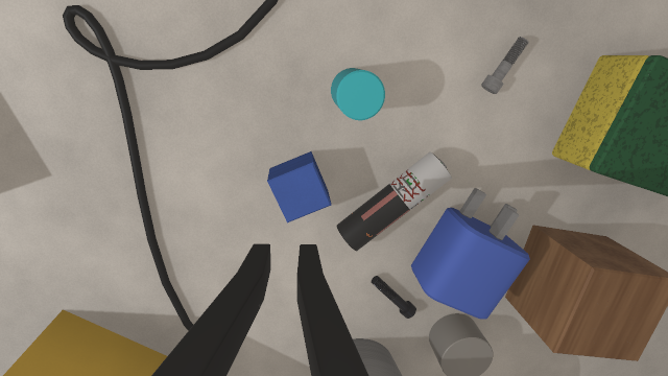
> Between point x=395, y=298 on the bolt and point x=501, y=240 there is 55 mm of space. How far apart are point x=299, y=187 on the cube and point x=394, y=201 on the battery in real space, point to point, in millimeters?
39 mm
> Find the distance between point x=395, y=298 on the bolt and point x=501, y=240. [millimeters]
55 mm
